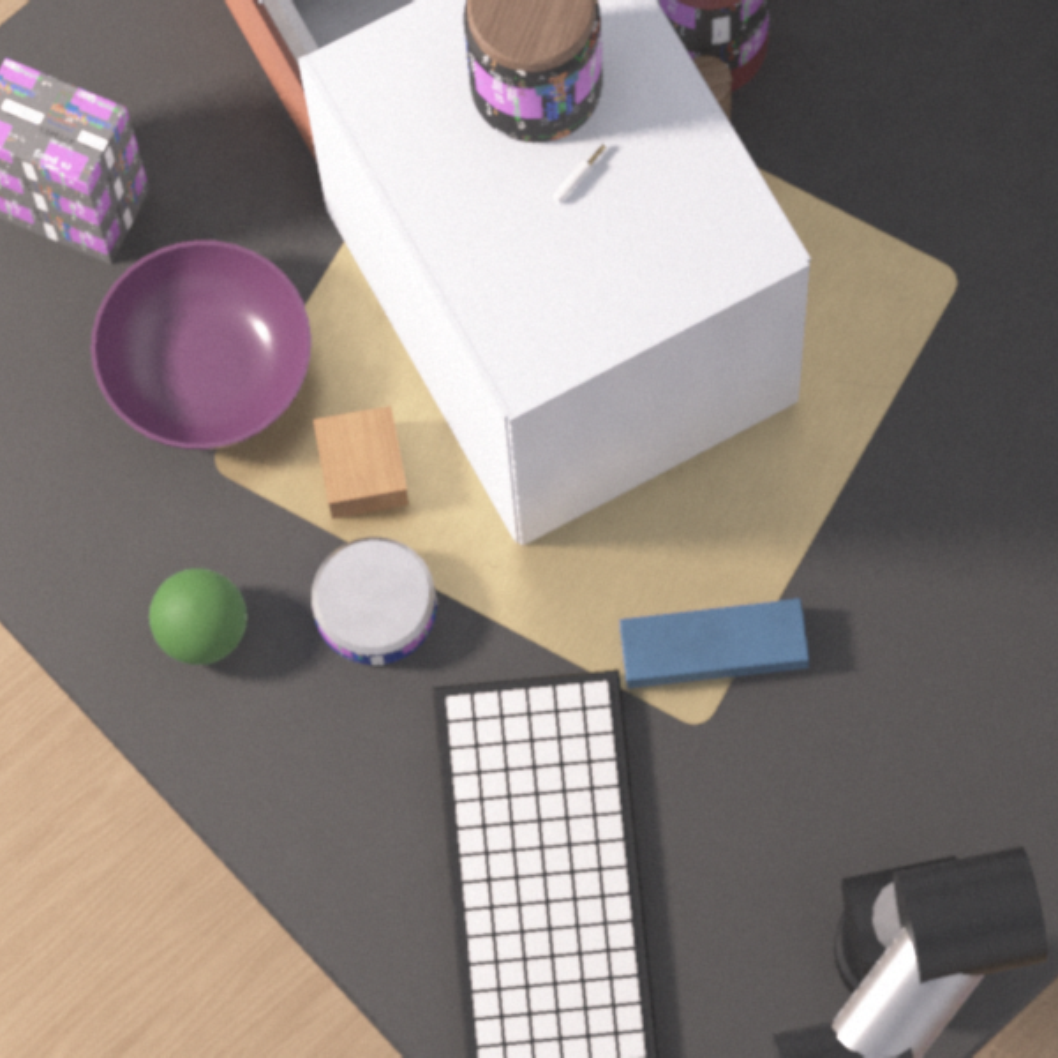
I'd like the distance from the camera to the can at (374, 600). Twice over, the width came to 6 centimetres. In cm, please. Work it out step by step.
True span = 6.0 cm, as given
Edge pixels: (316, 615), (433, 586)
Apparent span = √((433 − 316)² + (615 − 586)²) = 121 px
Focal length ≈ 4740 px
Depth = focal length × true span ÷ apparent span = 4740 × 6.0 ÷ 121 = 235.0 cm
